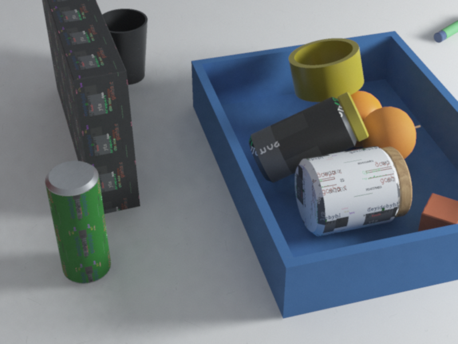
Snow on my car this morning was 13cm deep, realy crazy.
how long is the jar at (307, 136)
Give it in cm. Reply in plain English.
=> Around 13.1cm long.
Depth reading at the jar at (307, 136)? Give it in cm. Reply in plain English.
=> About 90.2cm from the camera.
